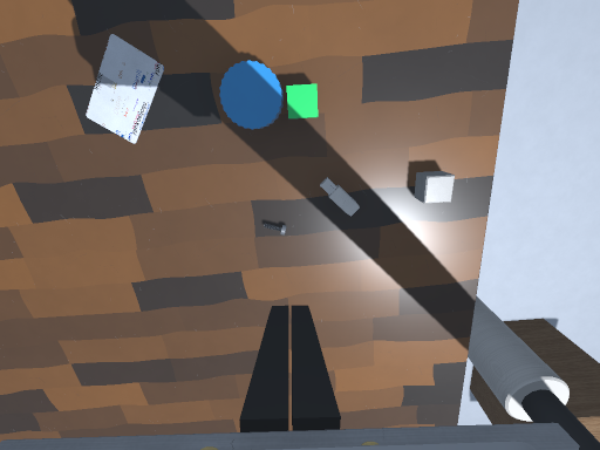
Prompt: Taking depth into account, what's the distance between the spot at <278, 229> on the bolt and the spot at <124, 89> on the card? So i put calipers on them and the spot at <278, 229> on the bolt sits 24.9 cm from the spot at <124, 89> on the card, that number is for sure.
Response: I get 24.9 cm.

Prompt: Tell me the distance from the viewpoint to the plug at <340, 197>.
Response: The depth is 35 cm.

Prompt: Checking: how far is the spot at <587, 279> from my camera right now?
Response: 161.8 cm from the camera.

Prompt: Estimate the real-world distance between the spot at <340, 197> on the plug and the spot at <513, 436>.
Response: Straight line: 29.3 cm.

